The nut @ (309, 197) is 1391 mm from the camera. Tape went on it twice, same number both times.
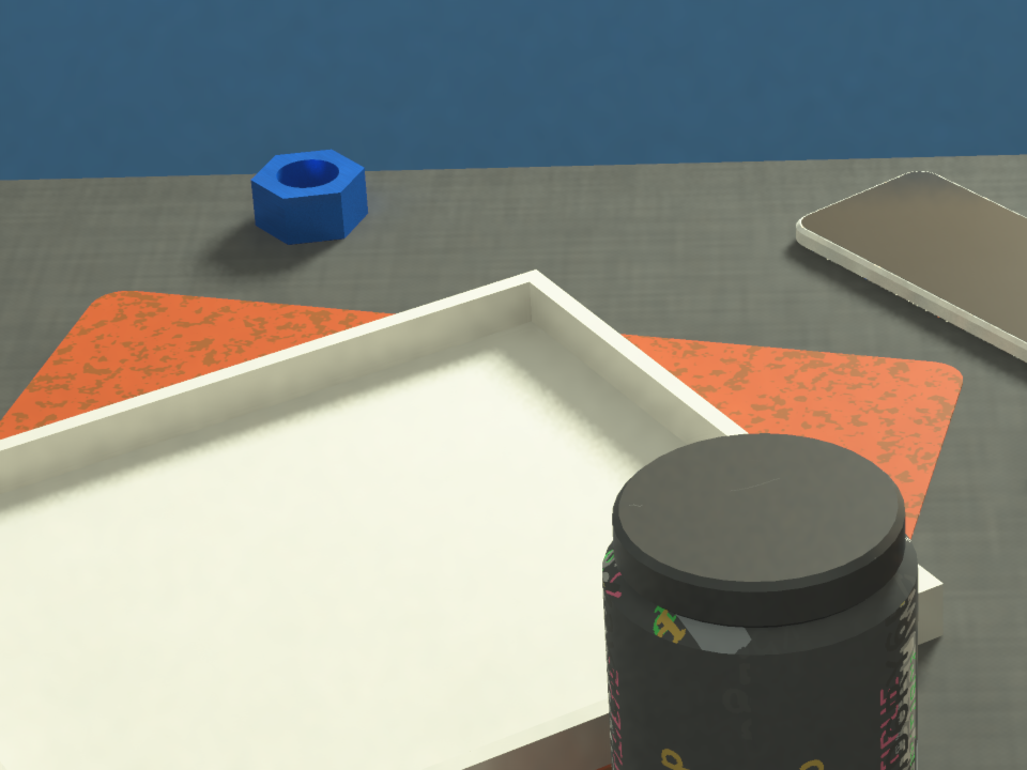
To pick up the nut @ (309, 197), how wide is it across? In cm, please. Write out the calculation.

Distance = 139.1 cm (as stated)
Edges: (254, 203), (365, 191)
Size in the image = sqrt((365 - 254)^2 + (203 - 191)^2) = 112 px
Focal length ≈ 3570 px
Real size = distance * size in the image / focal length = 139.1 * 112 / 3570 = 4.4 cm
